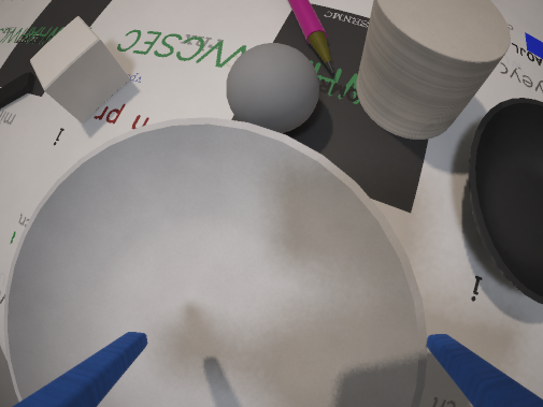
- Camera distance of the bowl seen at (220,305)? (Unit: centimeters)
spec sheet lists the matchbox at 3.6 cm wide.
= 13.6
